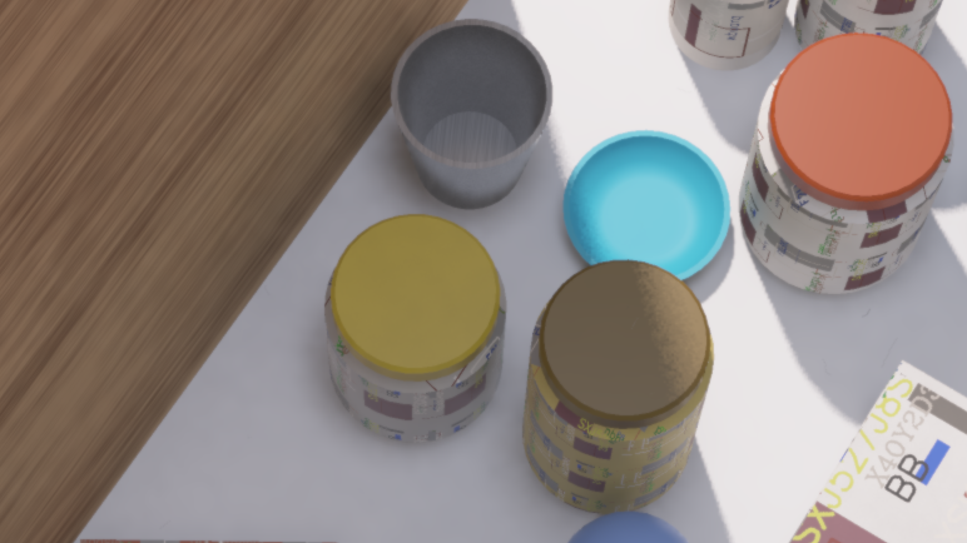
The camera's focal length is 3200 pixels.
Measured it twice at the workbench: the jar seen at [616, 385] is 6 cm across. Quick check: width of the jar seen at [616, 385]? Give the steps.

Actual span ~ 6.0 cm (from the question)
No estimate is needed, so the answer is 6.0 cm.
